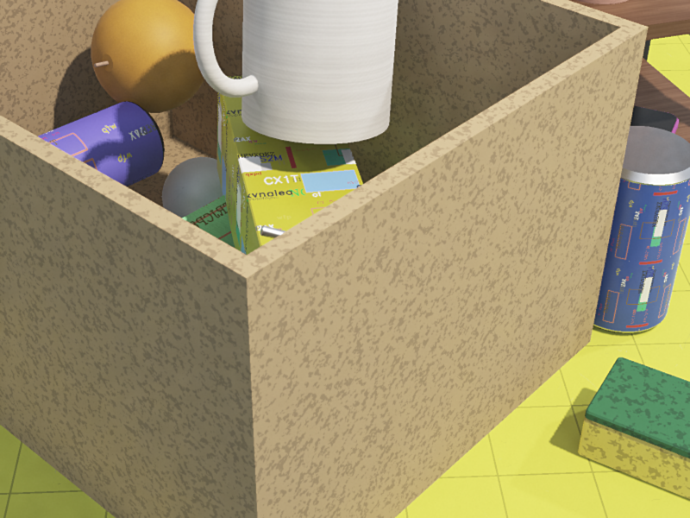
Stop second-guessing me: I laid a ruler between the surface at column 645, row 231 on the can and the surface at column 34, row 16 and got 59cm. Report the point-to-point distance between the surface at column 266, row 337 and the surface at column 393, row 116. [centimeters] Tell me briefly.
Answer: 45.5 cm
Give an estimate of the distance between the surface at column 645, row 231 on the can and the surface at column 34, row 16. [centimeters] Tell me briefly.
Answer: 59 cm
